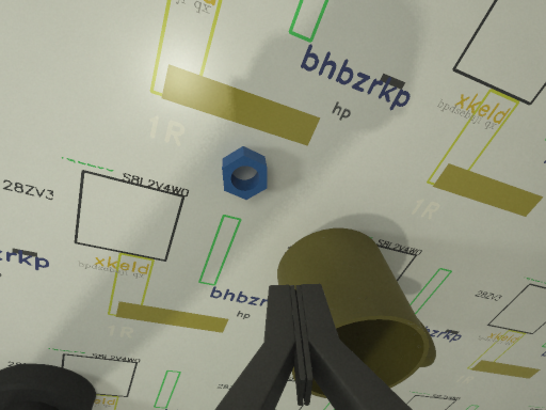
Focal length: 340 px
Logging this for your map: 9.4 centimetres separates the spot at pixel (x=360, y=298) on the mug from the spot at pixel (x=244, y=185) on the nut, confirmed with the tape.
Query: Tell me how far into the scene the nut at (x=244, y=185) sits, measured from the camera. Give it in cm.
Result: Around 21.1 centimetres.
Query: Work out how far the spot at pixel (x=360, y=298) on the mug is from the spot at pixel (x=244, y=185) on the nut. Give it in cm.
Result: 9.4 centimetres.
